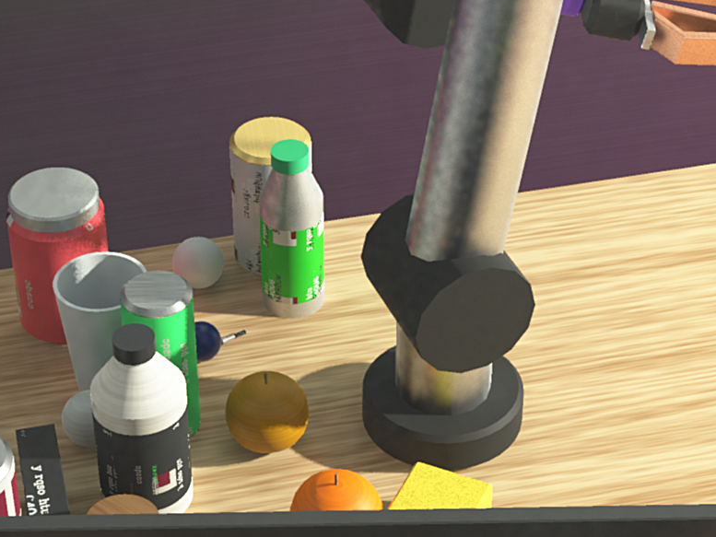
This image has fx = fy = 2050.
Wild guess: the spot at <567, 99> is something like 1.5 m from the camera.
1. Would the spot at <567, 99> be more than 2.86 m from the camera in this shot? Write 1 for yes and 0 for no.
0
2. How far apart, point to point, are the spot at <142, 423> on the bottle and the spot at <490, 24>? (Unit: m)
0.37 m.
